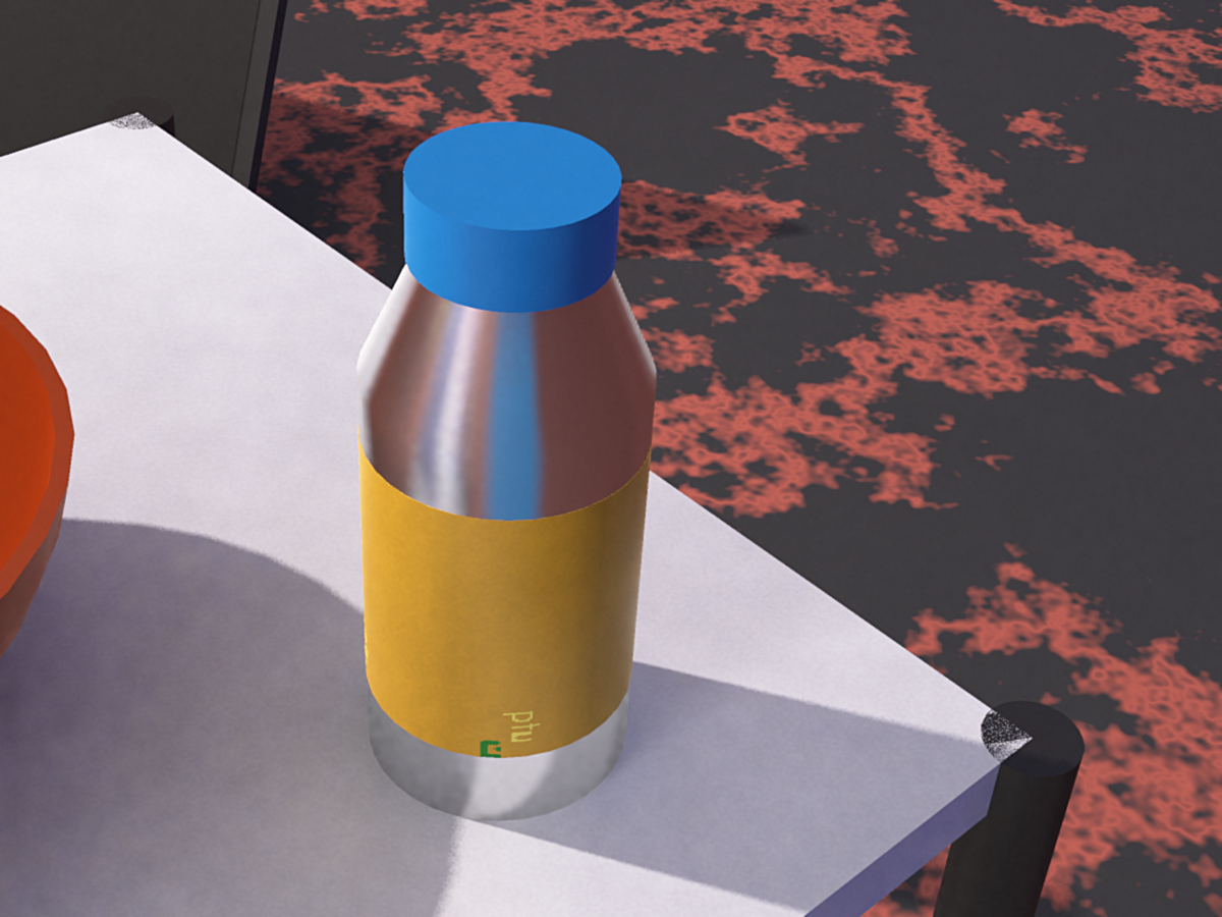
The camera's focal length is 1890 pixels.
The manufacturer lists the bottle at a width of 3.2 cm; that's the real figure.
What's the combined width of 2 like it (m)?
That would be 0.064 m.
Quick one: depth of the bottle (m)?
0.197 m from the camera.
